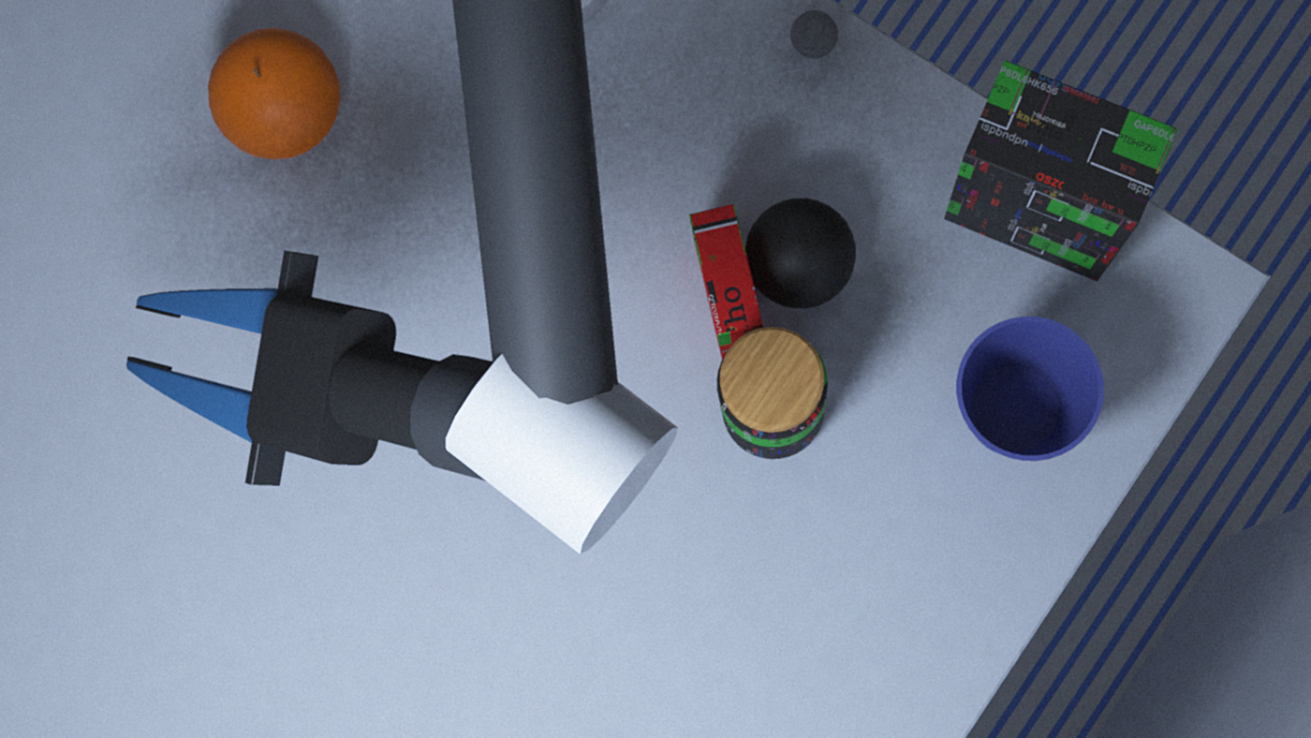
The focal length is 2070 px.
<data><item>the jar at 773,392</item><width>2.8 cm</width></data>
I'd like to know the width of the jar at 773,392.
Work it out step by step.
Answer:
Real span = 2.8 cm (your figure)
So the width is 2.8 cm.
